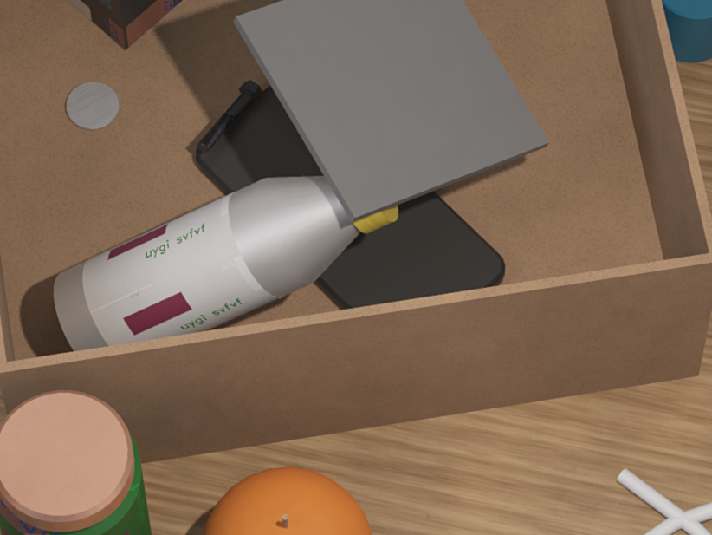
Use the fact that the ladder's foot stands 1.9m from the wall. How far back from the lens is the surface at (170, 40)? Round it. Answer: 1.7m
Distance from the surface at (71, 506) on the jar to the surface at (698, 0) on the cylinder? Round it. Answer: 0.4m
